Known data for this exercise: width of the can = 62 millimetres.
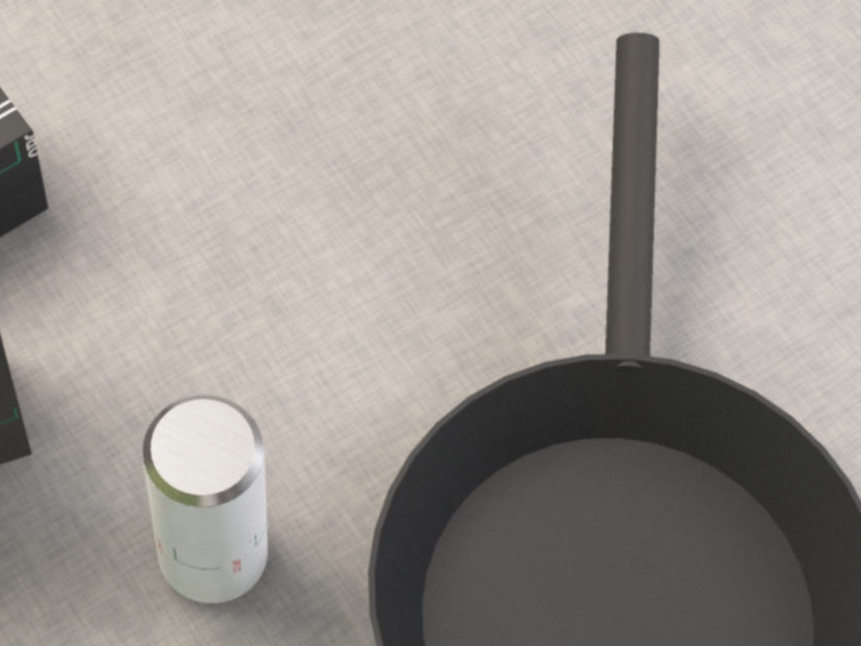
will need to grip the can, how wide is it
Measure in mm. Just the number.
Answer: 62
